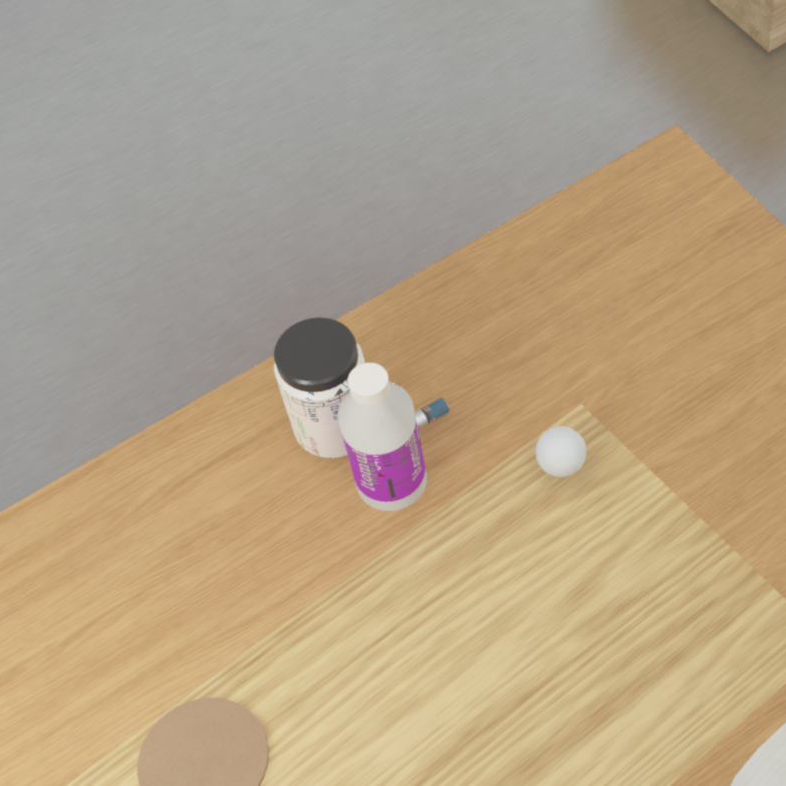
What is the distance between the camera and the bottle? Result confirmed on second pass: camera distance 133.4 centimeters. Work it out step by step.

Depth = 133.4 cm (given)
There's nothing to calculate: the depth is 133.4 cm.
